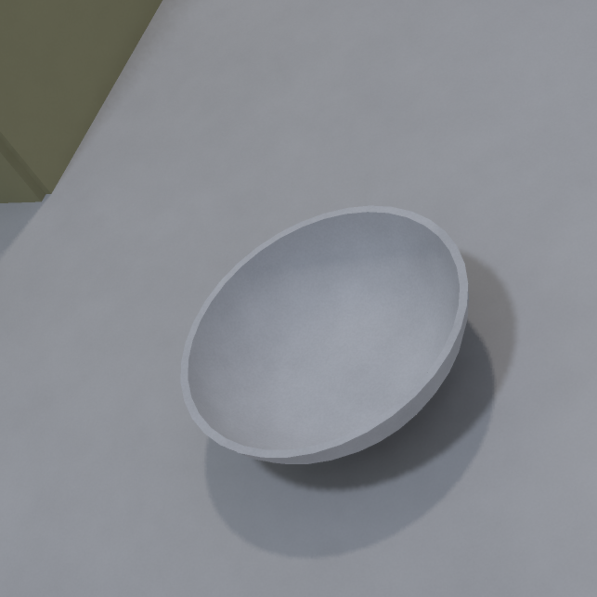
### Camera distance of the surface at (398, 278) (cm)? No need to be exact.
51cm.

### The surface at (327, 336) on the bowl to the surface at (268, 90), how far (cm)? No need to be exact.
17cm.

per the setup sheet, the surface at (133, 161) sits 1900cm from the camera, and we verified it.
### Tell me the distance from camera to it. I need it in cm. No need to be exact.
Roughly 65cm. The 1900cm figure must have the wrong number or unit.

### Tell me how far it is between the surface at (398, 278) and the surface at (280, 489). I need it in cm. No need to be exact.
9cm.

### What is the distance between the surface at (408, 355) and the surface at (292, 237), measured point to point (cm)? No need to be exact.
7cm.

